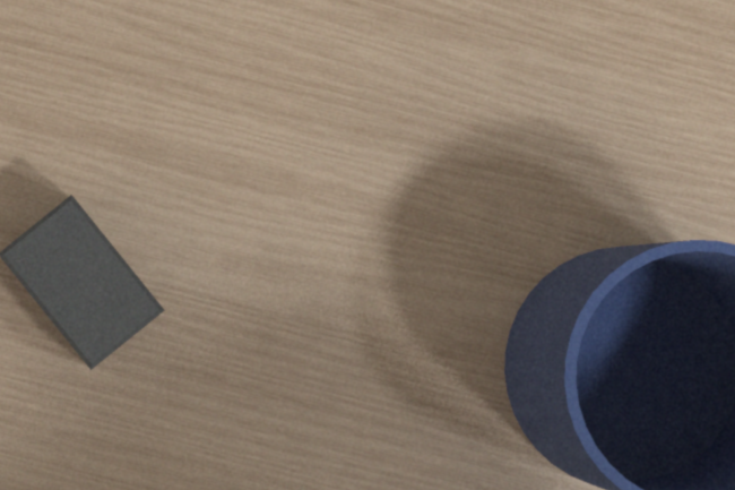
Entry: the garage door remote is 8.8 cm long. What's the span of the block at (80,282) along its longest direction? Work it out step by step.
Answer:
Depth ~ 69.0 cm
Endpoints: (34, 224), (127, 339)
Size in pixels = sqrt((127 - 34)**2 + (339 - 224)**2) = 148 px
Focal length ~ 2420 px
Actual size = depth * size in pixels / focal length = 69.0 * 148 / 2420 = 4.2 cm
